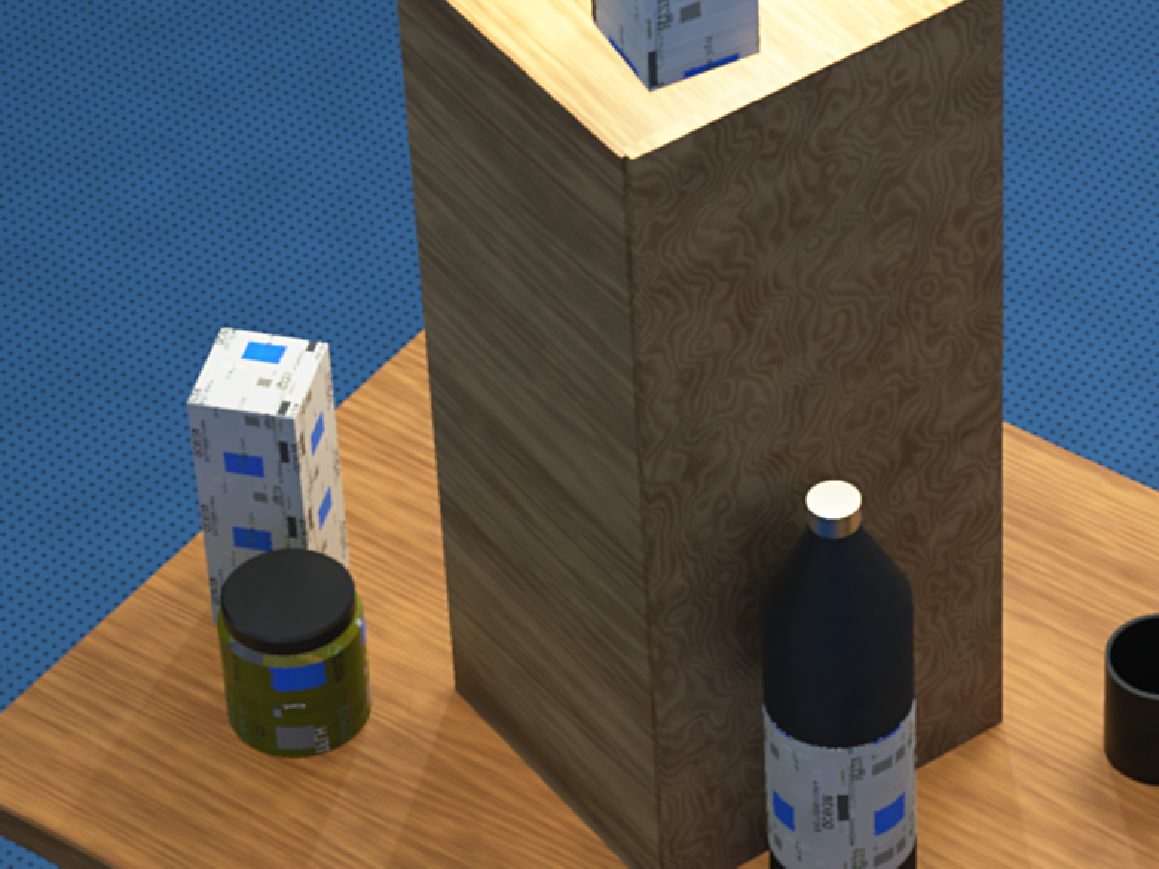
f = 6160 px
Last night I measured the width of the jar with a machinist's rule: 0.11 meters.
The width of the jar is 0.11 meters.
